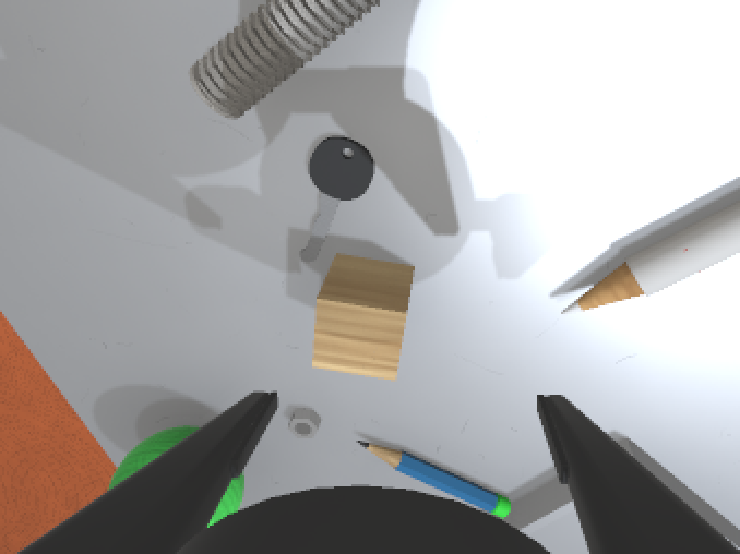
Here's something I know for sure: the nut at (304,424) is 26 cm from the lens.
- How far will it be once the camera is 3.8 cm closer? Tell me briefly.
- Going by the figure you gave, it's 22.2 cm.
